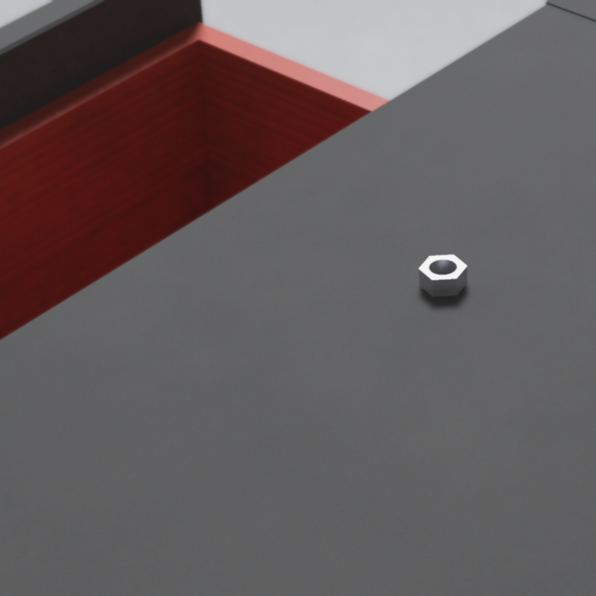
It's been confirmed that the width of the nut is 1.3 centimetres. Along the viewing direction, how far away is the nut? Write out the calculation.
Physical size ≈ 1.3 cm, as given
Endpoints: (420, 277), (466, 274)
Size in the image = √((466 − 420)² + (277 − 274)²) = 46 px
Focal length ≈ 2490 px
Distance from the camera = focal length × physical size ÷ size in the image = 2490 × 1.3 ÷ 46 = 70.4 cm
